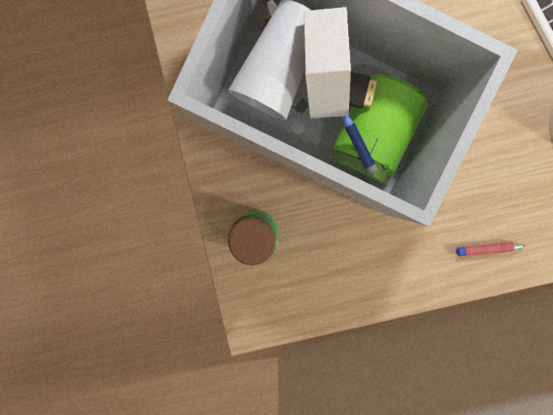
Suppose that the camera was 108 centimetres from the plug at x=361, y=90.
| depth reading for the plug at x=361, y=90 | 108 centimetres |
